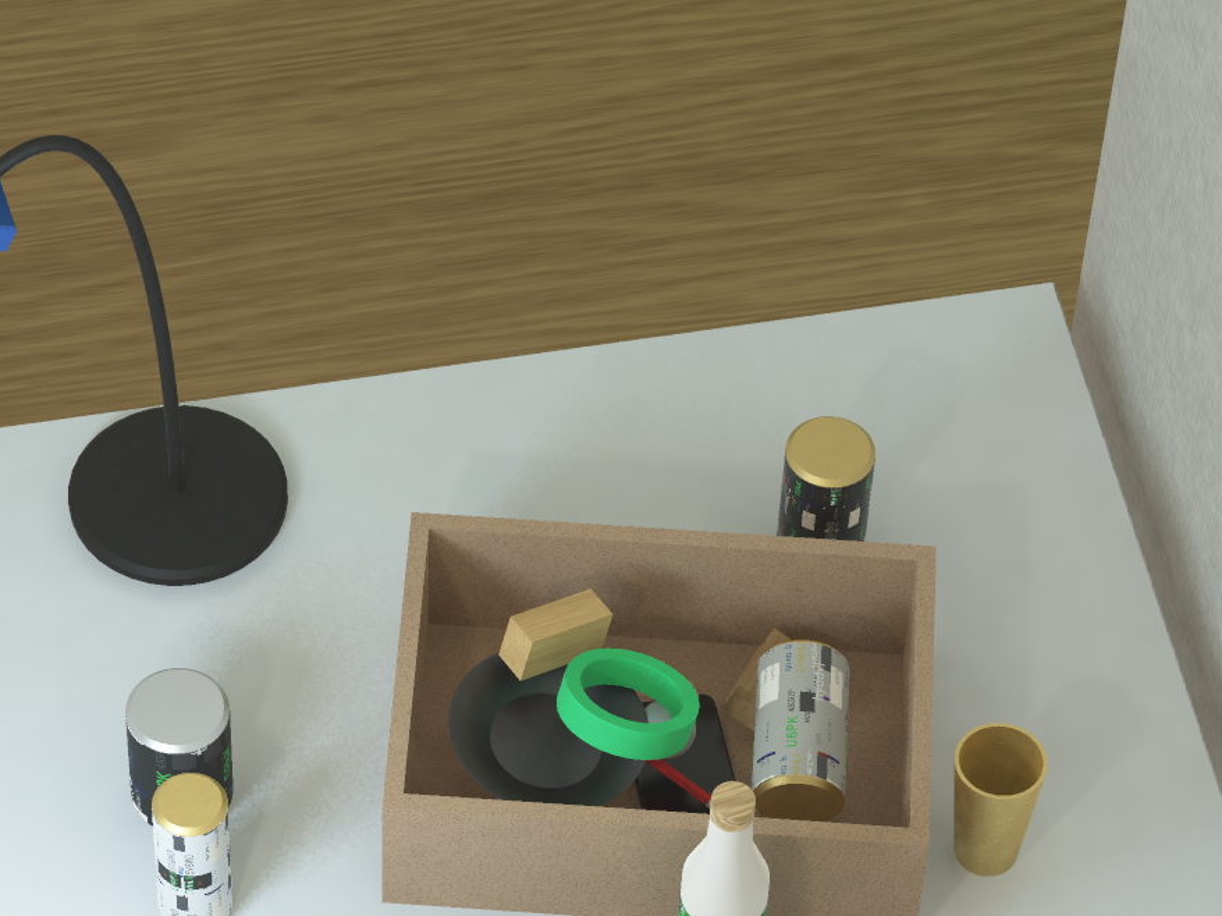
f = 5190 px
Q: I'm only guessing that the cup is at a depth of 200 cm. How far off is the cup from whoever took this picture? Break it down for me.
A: Physical size ~ 5.7 cm
Edge pixels: (955, 799), (1036, 799)
Apparent size = 1036 - 955 = 81 px
Depth = focal length * physical size / apparent size = 5190 * 5.7 / 81 = 365.2 cm
